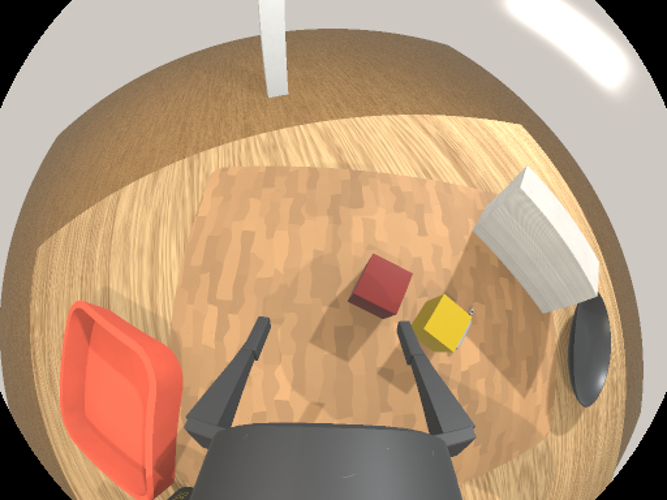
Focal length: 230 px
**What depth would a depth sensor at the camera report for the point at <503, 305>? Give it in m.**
0.19

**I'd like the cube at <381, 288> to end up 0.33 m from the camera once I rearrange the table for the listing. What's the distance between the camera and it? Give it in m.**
0.16

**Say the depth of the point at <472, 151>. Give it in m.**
0.29

